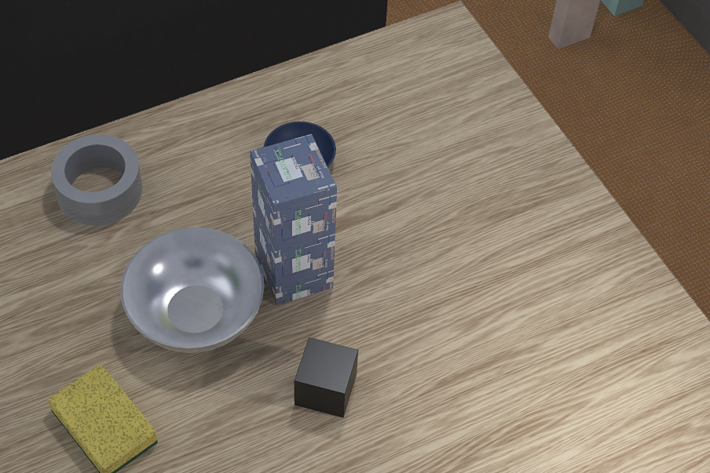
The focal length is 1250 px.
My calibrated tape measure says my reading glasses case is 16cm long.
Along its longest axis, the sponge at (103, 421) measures 11cm.
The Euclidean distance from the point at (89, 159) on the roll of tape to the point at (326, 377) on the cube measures 45cm.
